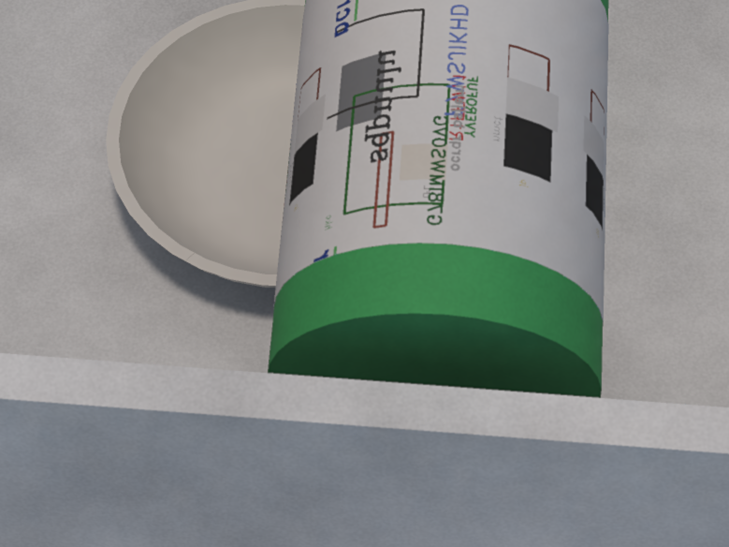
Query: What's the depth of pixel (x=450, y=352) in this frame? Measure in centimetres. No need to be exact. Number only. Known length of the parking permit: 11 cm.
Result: 40
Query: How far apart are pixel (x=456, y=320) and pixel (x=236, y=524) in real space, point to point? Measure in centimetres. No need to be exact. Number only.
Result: 7
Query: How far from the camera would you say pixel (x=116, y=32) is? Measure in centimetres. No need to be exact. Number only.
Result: 53
